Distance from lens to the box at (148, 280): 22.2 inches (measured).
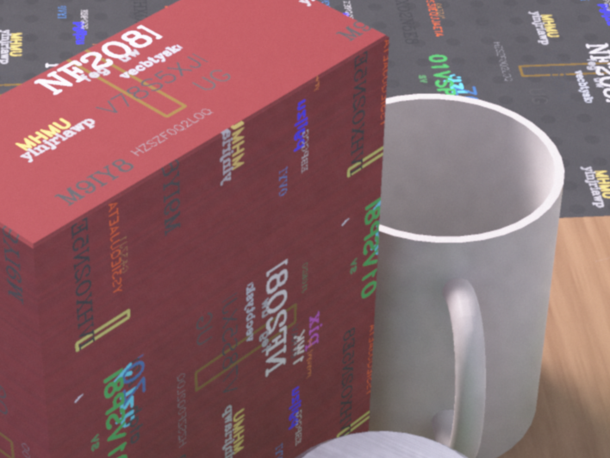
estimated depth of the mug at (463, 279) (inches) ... 26.5
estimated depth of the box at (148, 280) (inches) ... 22.2
